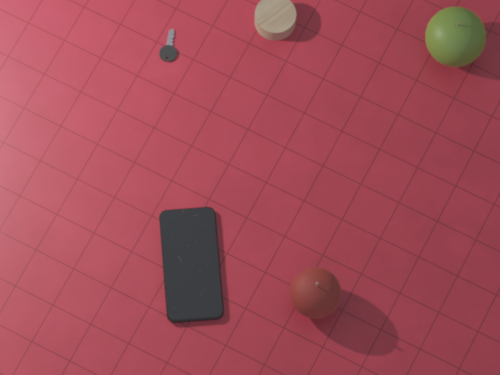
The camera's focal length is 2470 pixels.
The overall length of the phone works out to 0.15 m.
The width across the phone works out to 0.07 m.
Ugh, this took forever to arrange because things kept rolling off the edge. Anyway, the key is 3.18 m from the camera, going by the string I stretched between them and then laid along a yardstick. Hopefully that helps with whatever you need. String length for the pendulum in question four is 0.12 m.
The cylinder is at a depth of 3.17 m.
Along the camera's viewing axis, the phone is 3.07 m out.
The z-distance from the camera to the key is 3.18 m.
